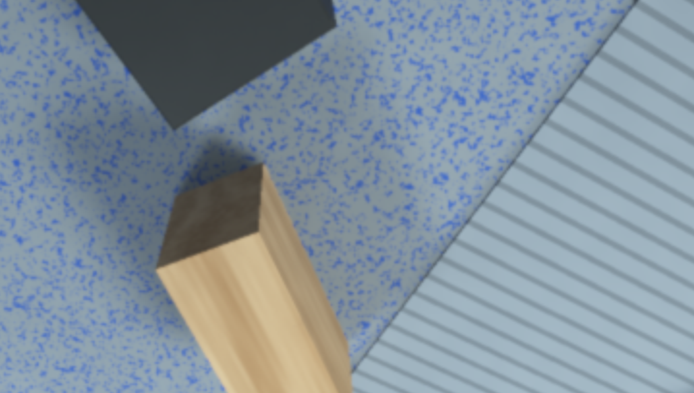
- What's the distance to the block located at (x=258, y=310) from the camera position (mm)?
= 245
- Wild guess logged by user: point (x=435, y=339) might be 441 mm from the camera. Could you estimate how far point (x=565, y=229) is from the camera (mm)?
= 293
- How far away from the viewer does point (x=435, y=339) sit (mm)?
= 311
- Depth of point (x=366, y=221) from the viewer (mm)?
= 288
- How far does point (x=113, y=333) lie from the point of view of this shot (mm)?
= 304
